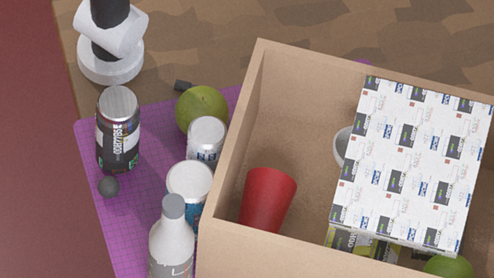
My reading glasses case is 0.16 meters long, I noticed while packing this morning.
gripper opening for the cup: 0.06 meters
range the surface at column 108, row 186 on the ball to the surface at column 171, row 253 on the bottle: 0.22 meters
